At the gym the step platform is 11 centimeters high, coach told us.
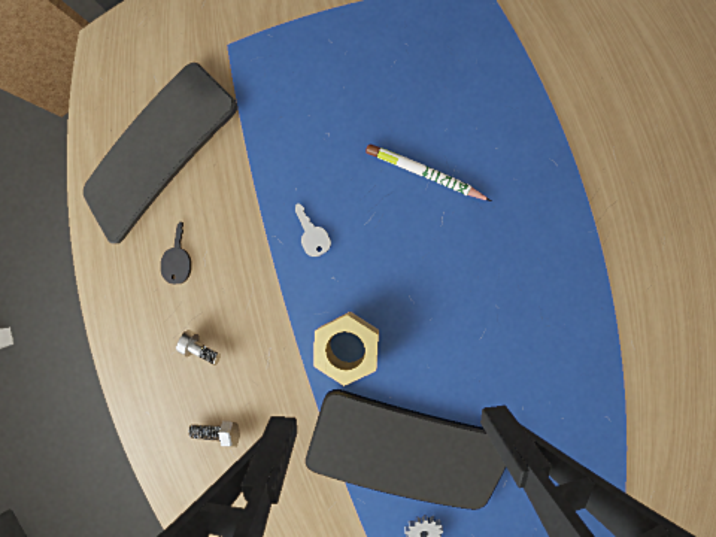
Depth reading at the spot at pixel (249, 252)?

Measured from the camera, the spot at pixel (249, 252) is 23.9 centimeters away.

